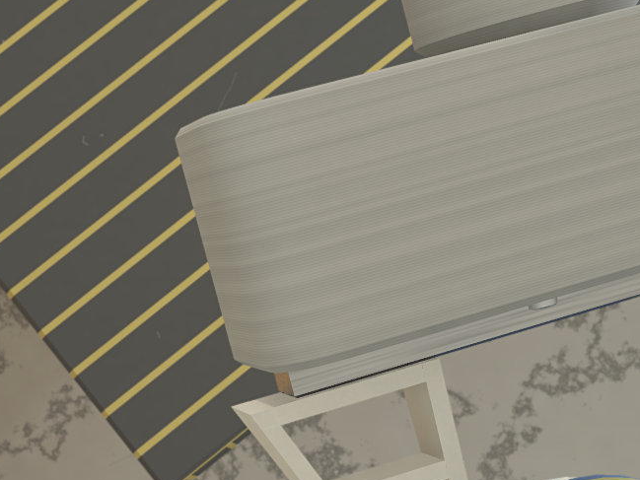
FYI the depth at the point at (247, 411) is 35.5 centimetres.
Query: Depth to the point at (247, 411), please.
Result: 35.5 centimetres
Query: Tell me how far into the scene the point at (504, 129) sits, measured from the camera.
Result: Approx. 34.2 centimetres
